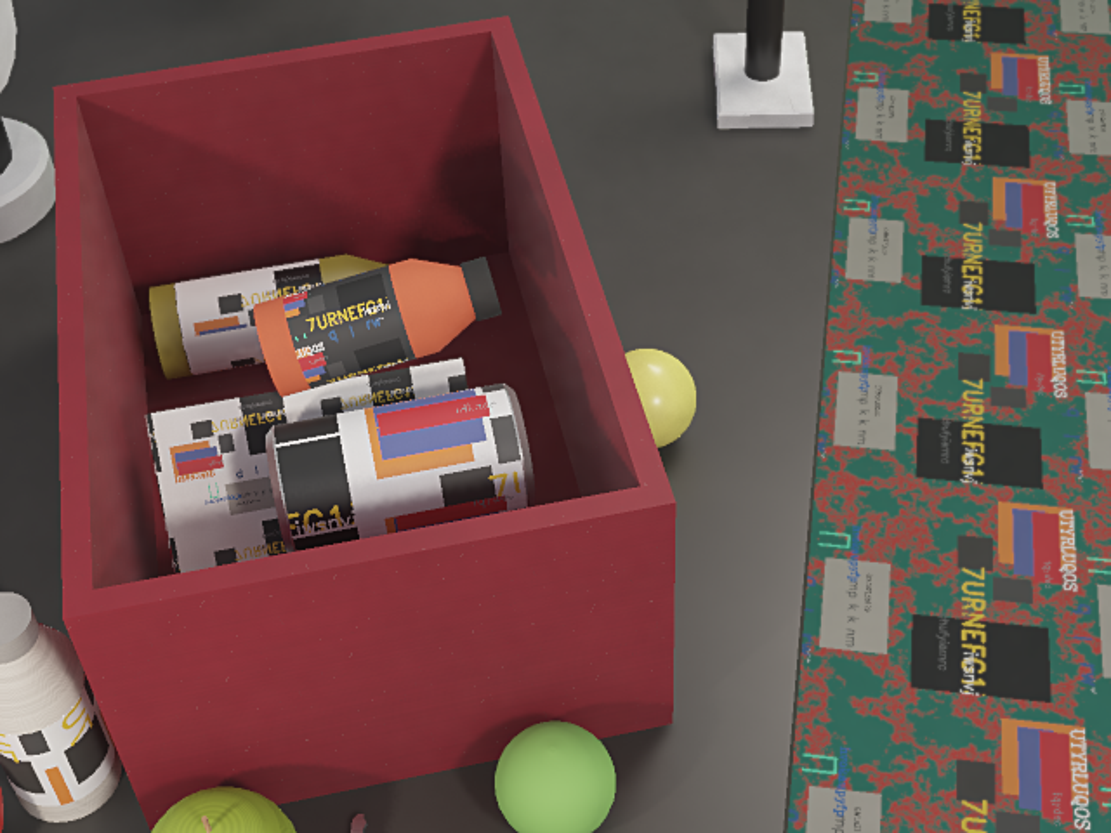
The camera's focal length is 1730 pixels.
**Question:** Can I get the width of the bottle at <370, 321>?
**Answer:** 4.7 centimetres

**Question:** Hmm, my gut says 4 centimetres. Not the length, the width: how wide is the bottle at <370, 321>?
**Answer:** 4.7 centimetres

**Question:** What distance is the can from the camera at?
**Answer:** 81.1 centimetres

